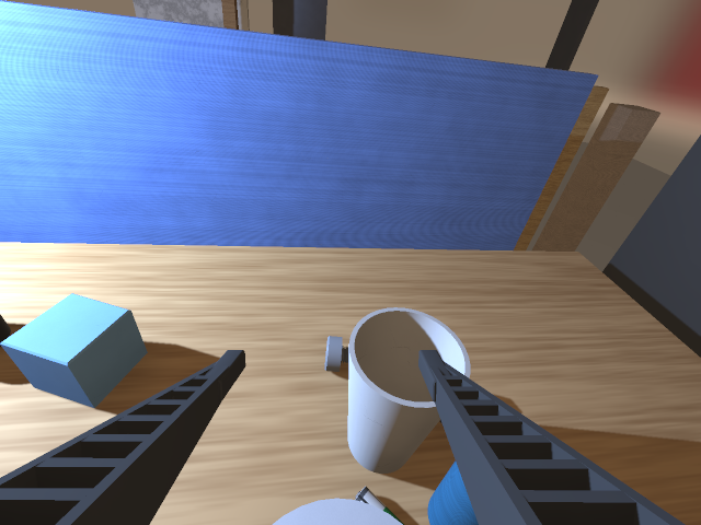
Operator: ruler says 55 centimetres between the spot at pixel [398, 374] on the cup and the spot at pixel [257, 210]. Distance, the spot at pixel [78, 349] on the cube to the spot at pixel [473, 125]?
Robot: Around 74.9 centimetres.
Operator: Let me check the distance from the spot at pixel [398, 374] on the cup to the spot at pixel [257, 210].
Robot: 55 centimetres.
